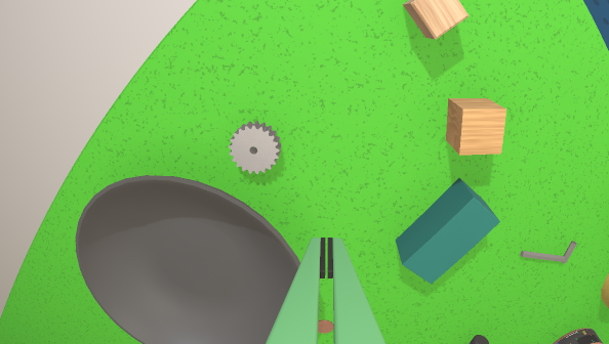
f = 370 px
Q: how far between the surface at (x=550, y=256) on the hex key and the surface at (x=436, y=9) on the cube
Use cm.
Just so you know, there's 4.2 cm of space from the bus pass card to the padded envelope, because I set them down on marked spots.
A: around 24.5 cm
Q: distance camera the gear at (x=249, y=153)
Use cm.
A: around 24.4 cm
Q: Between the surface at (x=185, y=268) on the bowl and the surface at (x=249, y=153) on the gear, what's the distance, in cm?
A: around 13 cm
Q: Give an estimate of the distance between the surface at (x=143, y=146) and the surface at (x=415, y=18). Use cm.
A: around 21.3 cm
